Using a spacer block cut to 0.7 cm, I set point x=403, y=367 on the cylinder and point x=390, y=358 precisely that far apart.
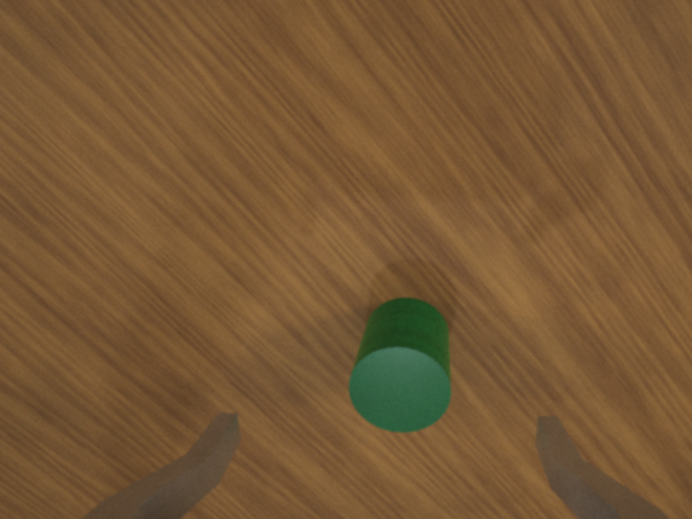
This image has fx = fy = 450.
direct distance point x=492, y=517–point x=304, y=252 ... 20.8 cm
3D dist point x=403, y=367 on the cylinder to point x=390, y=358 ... 0.7 cm
